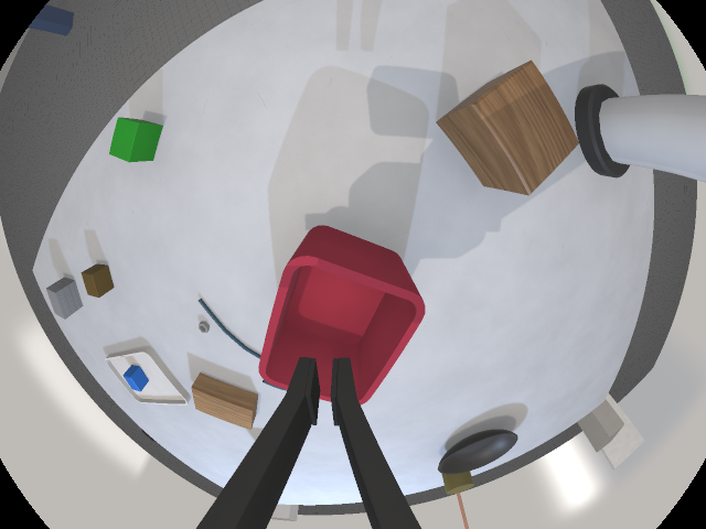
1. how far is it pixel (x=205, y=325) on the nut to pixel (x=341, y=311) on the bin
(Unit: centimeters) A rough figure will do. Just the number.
13
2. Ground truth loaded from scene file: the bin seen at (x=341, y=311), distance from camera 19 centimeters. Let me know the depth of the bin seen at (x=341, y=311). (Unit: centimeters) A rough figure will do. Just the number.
19
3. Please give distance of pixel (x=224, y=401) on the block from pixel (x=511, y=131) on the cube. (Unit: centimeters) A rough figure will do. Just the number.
32
